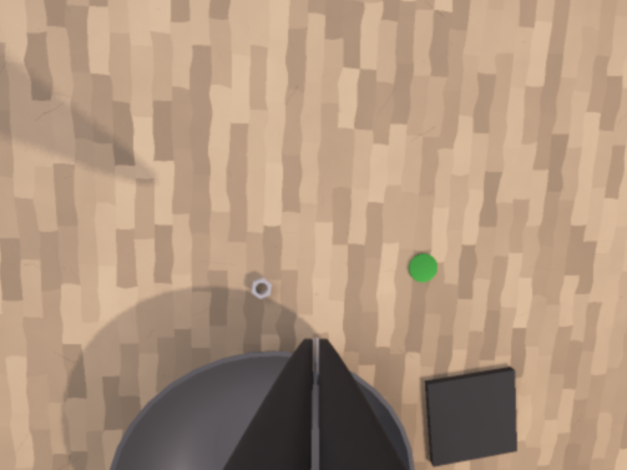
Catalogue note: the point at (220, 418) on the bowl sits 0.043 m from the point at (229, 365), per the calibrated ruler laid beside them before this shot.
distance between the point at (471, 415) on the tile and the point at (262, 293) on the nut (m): 0.144
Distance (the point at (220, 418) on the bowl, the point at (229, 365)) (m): 0.043
